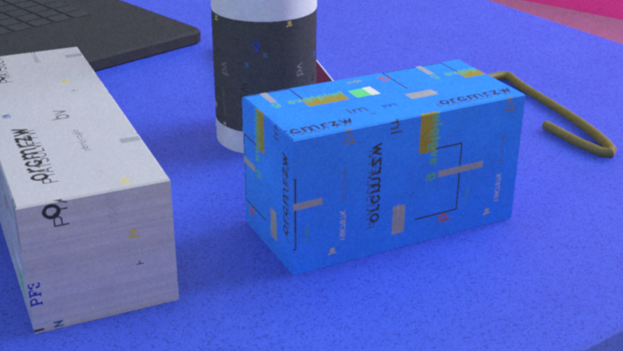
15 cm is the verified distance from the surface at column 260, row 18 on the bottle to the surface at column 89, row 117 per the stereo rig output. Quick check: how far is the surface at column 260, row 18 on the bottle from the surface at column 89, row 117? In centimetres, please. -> 15 cm
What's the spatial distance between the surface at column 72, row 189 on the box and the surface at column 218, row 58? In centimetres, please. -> Around 22.9 cm
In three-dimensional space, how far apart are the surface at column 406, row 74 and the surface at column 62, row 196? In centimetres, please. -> Around 23.8 cm
